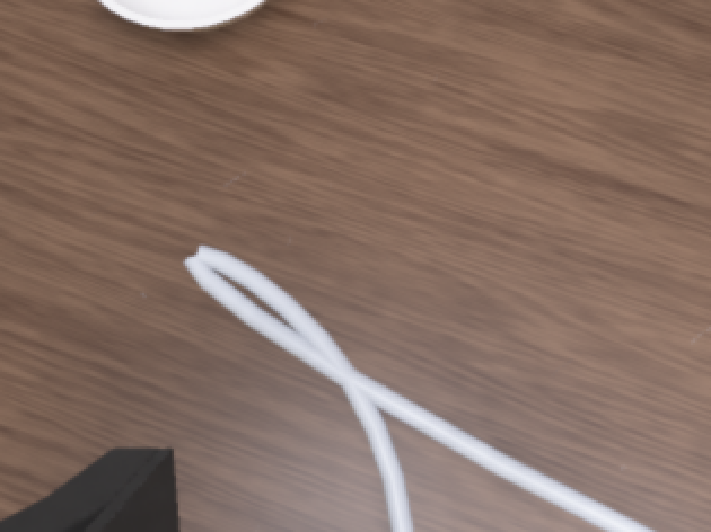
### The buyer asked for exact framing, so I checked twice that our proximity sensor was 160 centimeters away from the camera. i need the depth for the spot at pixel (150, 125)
~24.6 centimeters.

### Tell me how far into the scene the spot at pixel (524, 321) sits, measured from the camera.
~21.1 centimeters.

